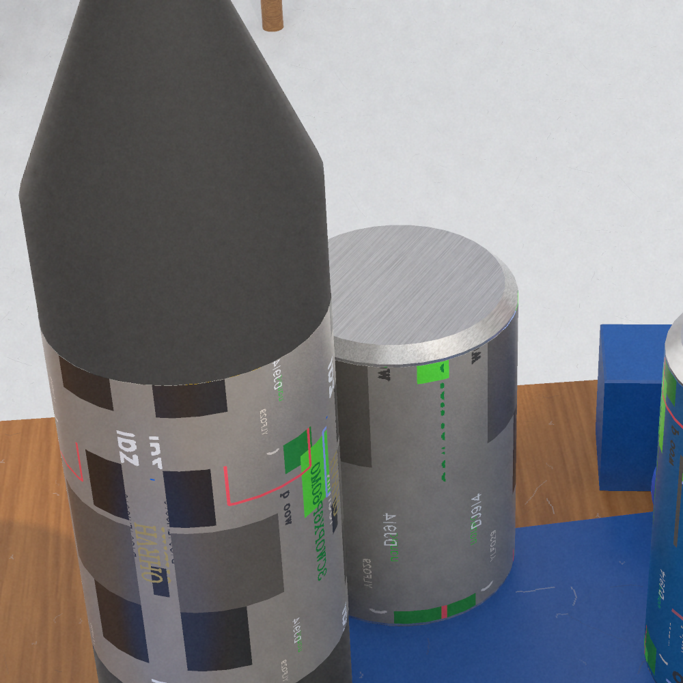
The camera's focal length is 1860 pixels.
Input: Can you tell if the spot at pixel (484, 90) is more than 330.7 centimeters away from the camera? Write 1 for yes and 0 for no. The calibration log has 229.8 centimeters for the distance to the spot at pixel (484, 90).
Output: 0
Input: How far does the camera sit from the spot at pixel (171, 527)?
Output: ~48.3 centimeters
